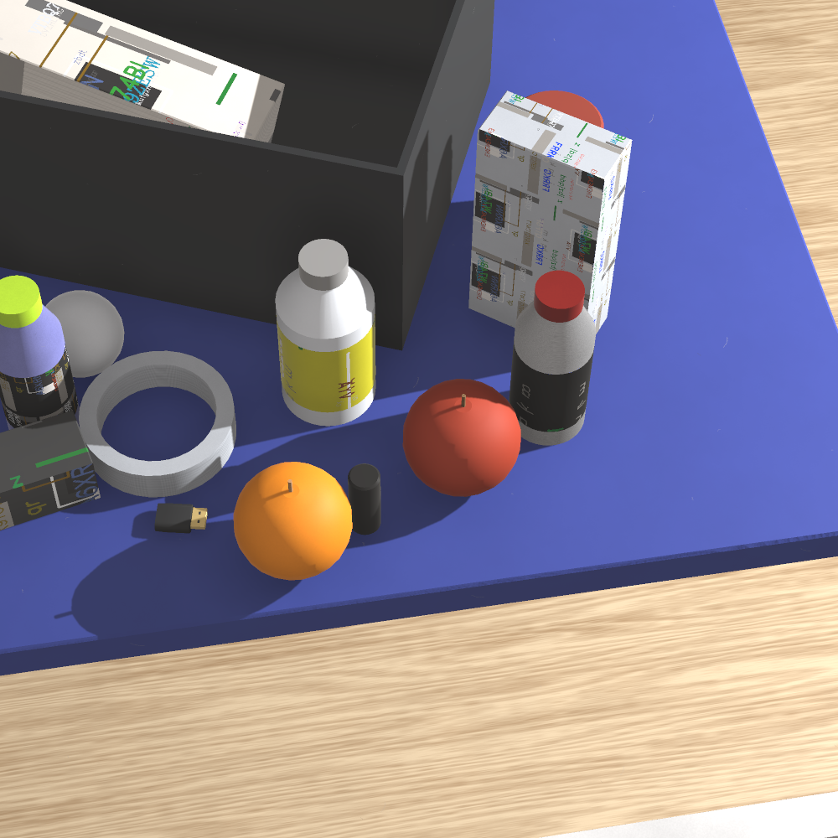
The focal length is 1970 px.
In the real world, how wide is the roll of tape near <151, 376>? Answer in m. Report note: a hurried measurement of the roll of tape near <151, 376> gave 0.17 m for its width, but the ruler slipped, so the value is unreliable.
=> approx. 0.097 m
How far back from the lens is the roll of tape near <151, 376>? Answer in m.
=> approx. 1.279 m
